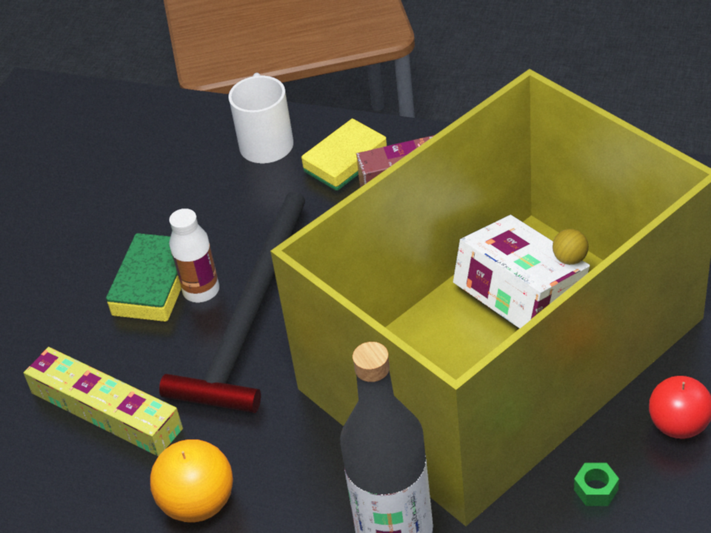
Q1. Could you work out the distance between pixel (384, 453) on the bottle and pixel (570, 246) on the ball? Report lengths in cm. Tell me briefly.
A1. Estimated: 41cm.

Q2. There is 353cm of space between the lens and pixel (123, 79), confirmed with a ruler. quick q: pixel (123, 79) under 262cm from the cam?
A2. Nope

